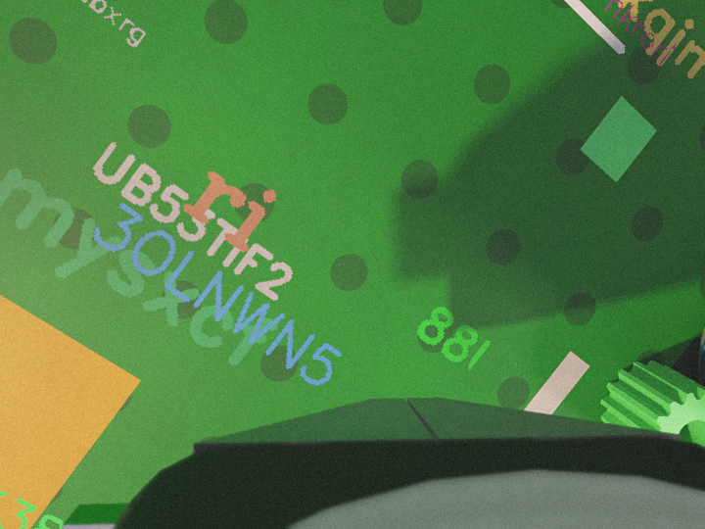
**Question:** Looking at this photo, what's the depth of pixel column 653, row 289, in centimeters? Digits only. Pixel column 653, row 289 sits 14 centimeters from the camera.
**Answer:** 14

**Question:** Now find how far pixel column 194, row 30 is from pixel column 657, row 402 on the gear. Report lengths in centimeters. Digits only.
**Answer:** 11

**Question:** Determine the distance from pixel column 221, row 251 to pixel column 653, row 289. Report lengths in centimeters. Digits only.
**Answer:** 9

